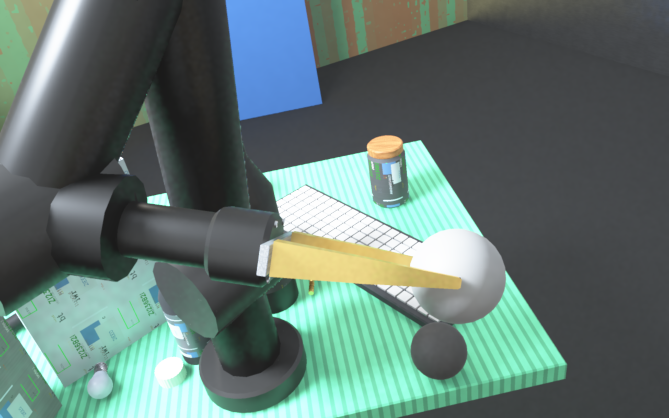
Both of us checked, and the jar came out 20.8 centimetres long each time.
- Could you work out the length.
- 20.8 centimetres
